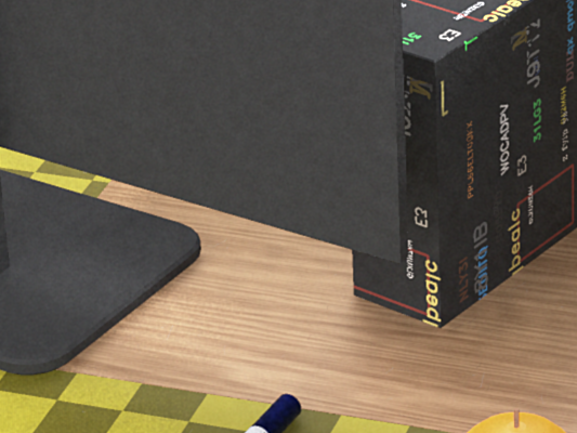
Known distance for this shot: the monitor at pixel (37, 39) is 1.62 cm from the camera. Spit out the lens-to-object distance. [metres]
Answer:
Roughly 1.62 m. The 1.62 cm figure must have the wrong number or unit.
